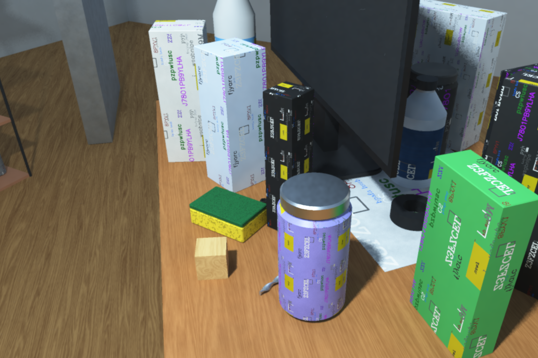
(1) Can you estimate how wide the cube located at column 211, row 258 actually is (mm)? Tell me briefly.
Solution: Just about 37 millimeters.
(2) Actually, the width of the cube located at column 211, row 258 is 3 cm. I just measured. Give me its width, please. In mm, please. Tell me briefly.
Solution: 30 millimeters
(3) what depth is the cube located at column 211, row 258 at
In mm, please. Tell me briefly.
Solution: 459 millimeters from the camera.
